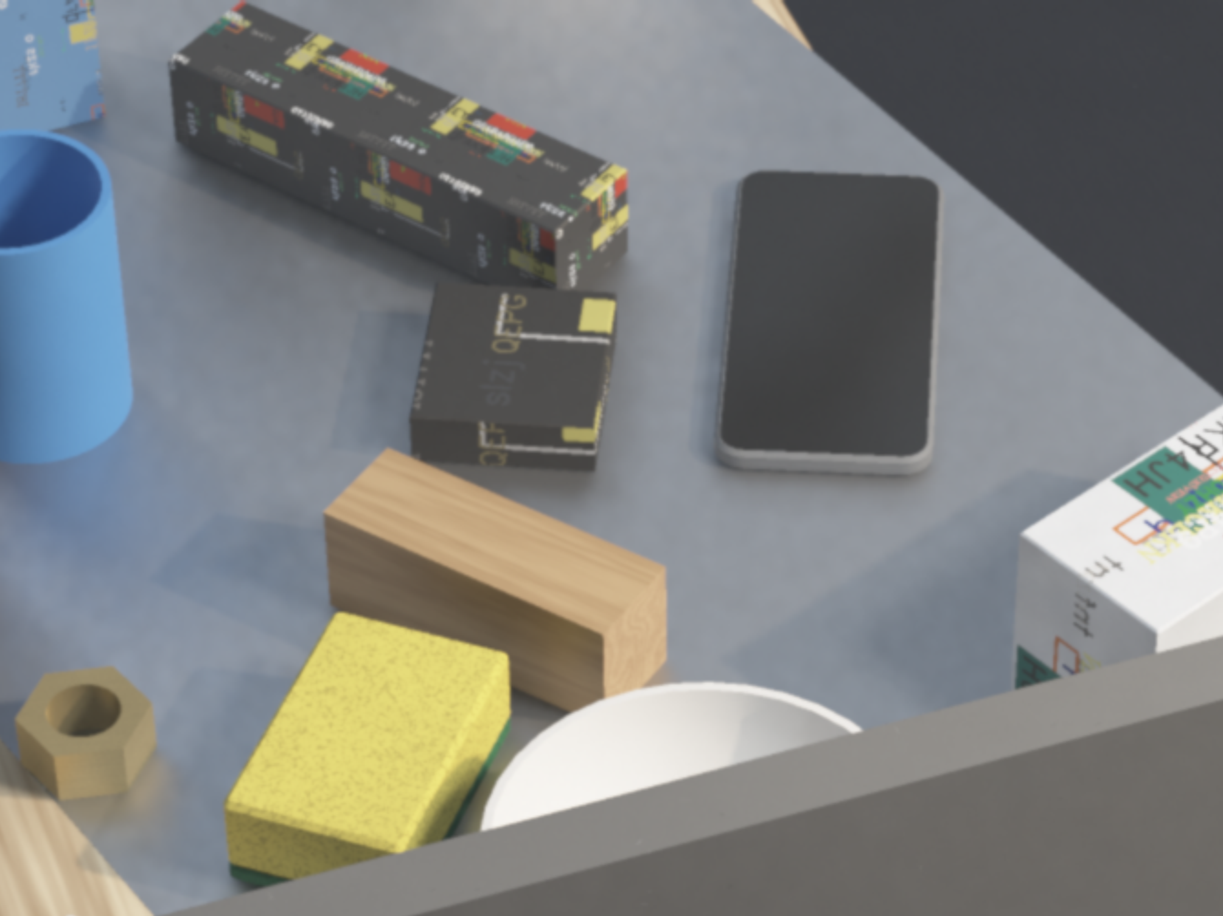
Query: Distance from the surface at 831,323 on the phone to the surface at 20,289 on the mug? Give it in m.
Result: 0.29 m
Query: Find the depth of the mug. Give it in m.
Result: 1.74 m
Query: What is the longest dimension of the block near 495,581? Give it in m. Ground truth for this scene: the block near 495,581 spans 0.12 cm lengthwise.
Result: I think there's been a mix-up: it looks like 0.12 m, not 0.12 cm.
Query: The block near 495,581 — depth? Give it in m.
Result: 1.69 m
